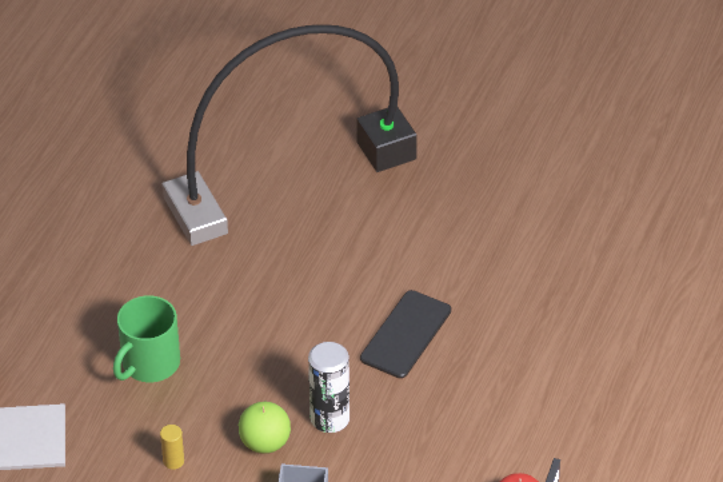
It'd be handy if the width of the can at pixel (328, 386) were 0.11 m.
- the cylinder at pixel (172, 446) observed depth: 3.43 m
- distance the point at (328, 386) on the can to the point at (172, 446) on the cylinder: 0.22 m
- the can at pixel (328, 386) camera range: 3.42 m
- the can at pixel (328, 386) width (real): 0.05 m
